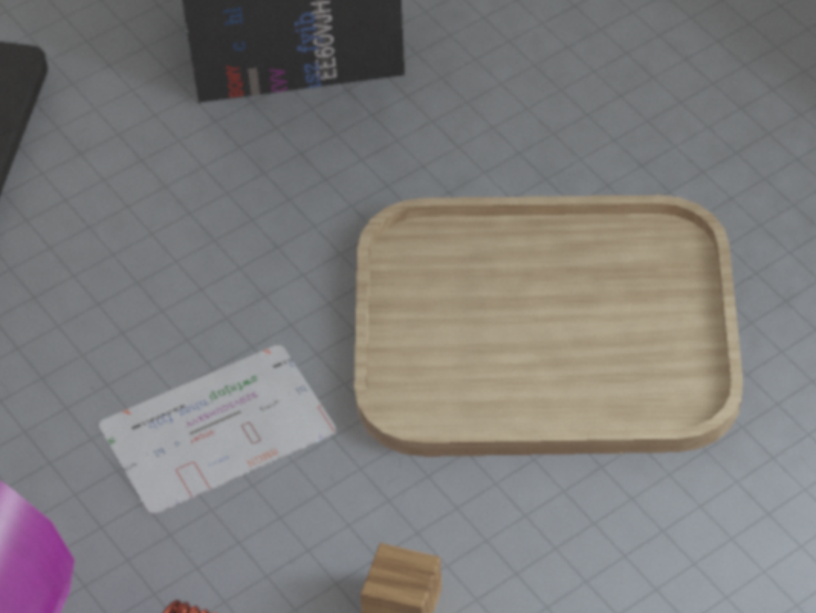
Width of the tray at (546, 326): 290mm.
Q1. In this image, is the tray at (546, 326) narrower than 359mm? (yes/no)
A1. Yes

